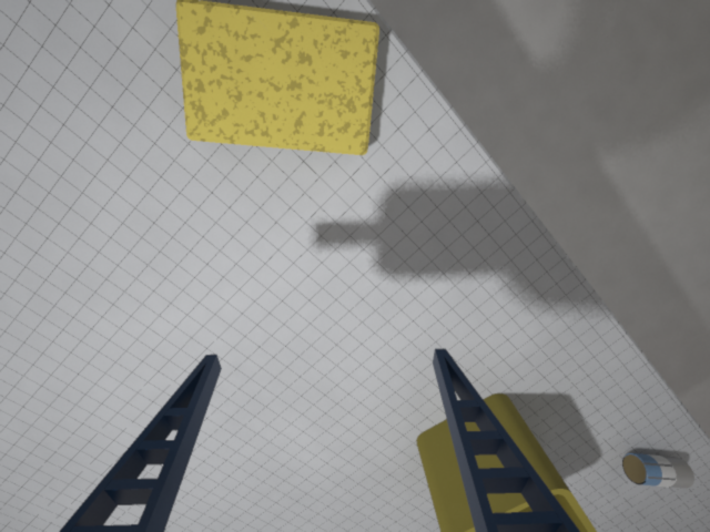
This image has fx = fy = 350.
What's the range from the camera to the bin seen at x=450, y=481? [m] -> ~0.264 m
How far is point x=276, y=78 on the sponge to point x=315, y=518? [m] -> ~0.382 m
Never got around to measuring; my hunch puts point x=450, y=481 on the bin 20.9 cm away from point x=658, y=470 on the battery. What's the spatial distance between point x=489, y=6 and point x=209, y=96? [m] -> ~0.894 m
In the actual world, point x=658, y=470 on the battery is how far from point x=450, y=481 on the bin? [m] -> ~0.215 m
